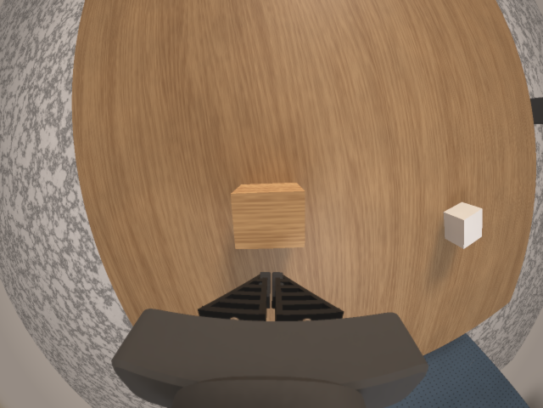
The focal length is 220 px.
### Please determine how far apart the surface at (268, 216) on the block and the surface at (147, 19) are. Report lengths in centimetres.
roughly 28.5 centimetres

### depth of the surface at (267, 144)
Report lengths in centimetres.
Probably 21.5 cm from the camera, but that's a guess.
Depth: 21 centimetres.

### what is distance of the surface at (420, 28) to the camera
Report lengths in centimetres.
About 17.3 centimetres.

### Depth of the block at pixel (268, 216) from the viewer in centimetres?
Maybe 16.6 centimetres.

